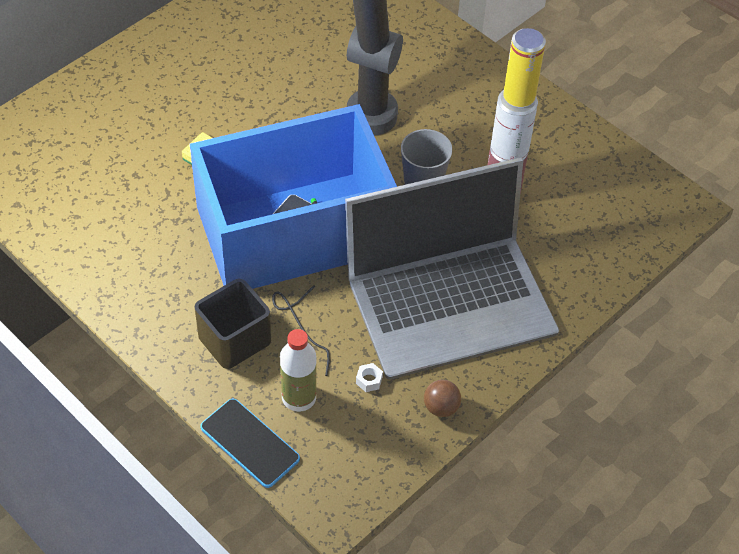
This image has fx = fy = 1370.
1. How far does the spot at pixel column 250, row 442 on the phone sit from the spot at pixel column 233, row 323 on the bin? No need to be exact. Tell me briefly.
Somewhere around 0.2 m.
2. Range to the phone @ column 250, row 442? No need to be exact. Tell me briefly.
The camera is 2.1 m from the phone @ column 250, row 442.
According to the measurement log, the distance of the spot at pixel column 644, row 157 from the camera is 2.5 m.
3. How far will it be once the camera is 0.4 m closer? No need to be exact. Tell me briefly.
That comes to 2.1 m.
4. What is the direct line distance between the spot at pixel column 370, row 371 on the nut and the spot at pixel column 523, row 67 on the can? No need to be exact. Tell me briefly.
Straight line: 0.5 m.
